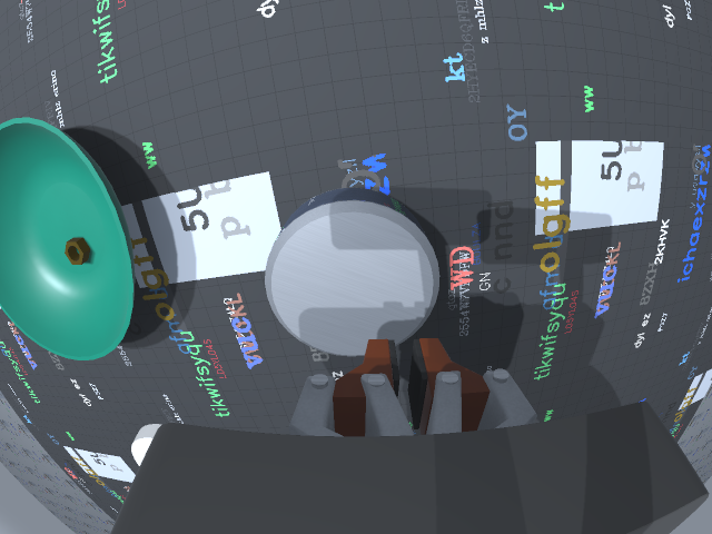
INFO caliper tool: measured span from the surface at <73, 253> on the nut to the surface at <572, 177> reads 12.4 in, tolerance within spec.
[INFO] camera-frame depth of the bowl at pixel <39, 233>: 7.2 in.
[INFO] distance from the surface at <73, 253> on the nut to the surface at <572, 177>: 12.4 in.
